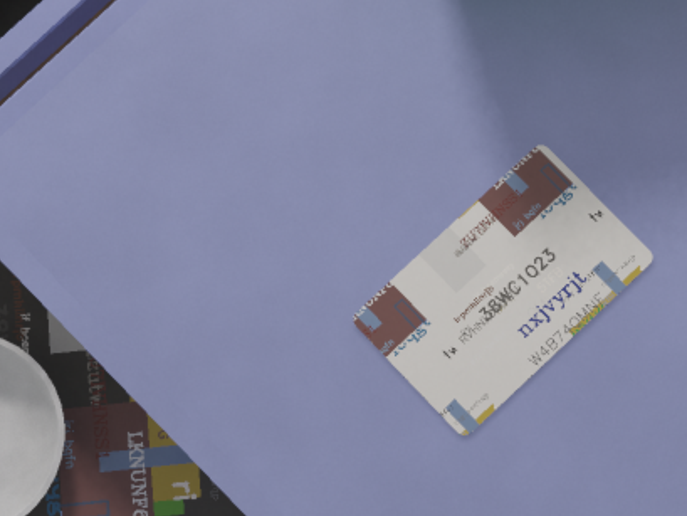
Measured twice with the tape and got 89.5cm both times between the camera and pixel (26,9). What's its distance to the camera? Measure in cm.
89.5
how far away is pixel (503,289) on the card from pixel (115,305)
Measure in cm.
9.1
